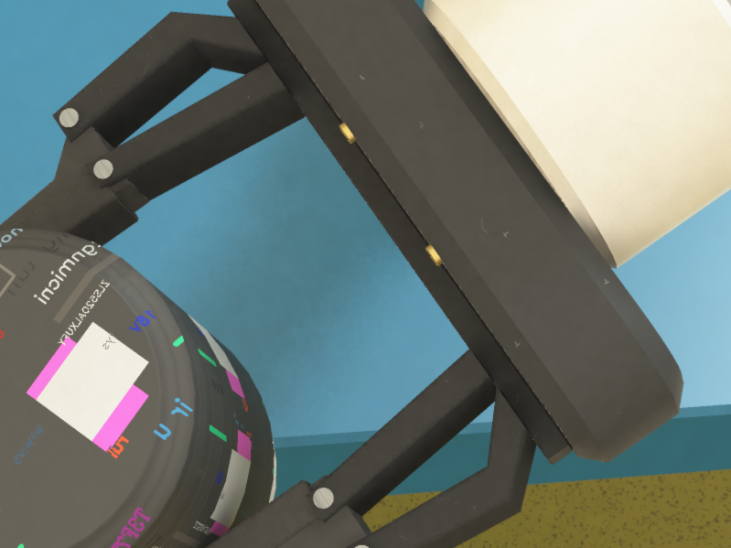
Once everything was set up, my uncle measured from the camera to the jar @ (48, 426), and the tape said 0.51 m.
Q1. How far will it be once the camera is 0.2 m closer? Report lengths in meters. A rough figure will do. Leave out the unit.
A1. 0.31

